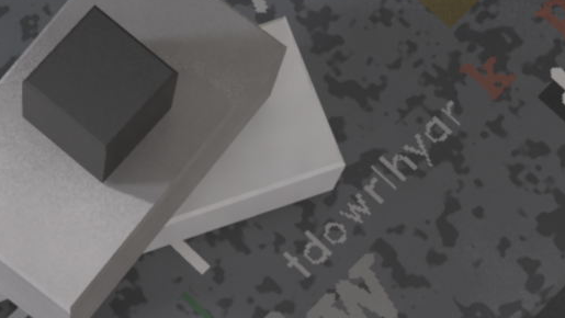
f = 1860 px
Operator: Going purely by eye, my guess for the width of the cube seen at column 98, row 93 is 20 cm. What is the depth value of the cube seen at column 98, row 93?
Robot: 39.3 cm
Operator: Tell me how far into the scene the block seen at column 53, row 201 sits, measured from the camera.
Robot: 41.2 cm
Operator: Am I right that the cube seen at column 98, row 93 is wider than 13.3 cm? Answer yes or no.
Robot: no
